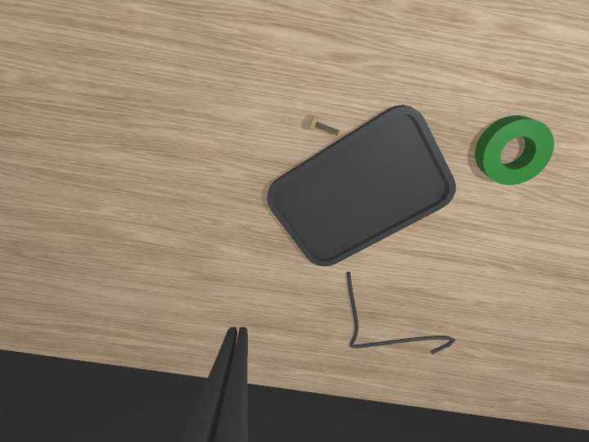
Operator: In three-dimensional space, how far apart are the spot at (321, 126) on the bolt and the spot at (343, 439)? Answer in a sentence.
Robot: Going straight from the spot at (321, 126) on the bolt to the spot at (343, 439) covers 531 millimetres.
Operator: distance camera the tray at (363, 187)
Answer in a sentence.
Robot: The camera sees the tray at (363, 187) at a depth of 380 millimetres.
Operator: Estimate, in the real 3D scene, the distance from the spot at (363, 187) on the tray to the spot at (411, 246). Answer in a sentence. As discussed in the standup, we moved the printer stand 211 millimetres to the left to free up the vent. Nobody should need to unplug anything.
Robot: The direct distance between the spot at (363, 187) on the tray and the spot at (411, 246) works out to 96 millimetres.
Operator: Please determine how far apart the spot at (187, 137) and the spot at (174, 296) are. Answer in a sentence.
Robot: Measured in 3D, the distance from the spot at (187, 137) to the spot at (174, 296) is 206 millimetres.
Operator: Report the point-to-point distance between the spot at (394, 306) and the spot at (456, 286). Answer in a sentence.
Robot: The straight-line distance between the spot at (394, 306) and the spot at (456, 286) is 77 millimetres.
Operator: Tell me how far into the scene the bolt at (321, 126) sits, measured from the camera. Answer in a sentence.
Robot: The distance from the camera to the bolt at (321, 126) is 347 millimetres.
